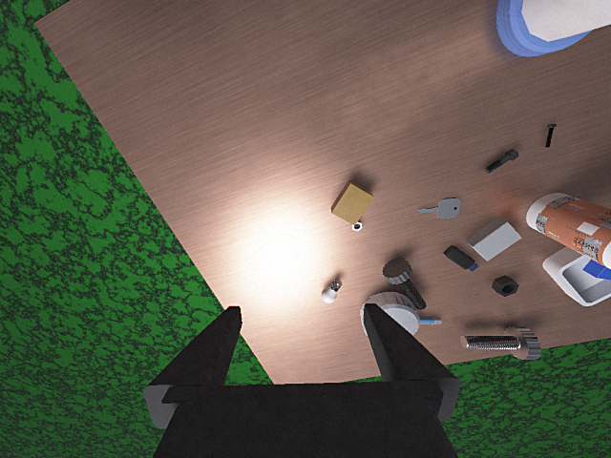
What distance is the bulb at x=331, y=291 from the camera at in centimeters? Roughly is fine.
35 centimeters

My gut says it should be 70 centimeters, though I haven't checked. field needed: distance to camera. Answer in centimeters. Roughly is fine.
35 centimeters

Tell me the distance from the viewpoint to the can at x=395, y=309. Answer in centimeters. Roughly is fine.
34 centimeters

